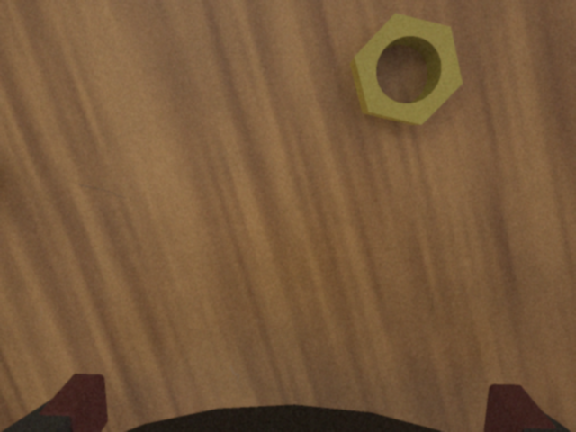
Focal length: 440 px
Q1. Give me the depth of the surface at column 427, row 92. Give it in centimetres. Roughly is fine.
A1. 9 centimetres.

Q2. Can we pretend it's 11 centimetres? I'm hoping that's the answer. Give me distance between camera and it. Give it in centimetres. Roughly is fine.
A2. 9 centimetres.

